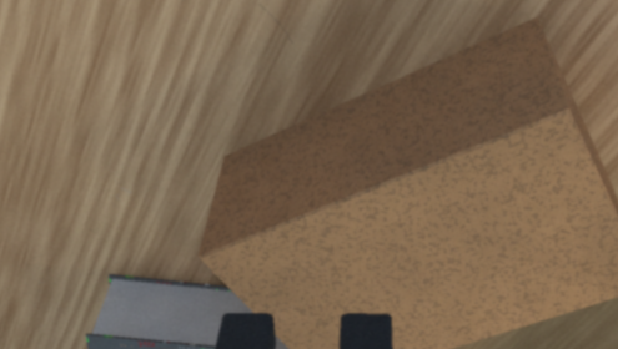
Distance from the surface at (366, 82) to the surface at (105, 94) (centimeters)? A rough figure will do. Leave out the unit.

9

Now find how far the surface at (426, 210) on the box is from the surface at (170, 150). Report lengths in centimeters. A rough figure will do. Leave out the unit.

11

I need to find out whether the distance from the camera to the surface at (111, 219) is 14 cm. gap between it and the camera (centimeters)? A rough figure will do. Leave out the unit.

31

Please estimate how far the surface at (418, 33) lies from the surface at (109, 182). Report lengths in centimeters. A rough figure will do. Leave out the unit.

14

